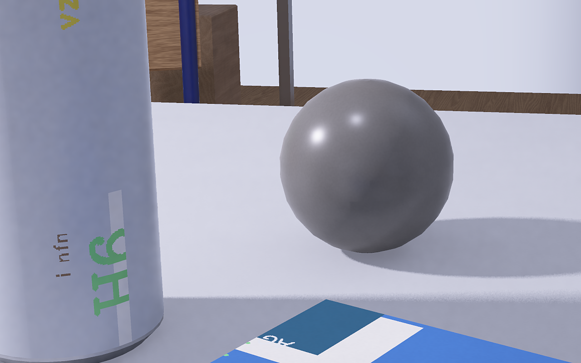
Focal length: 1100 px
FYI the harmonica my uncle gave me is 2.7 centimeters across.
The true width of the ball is 5.5 centimeters.
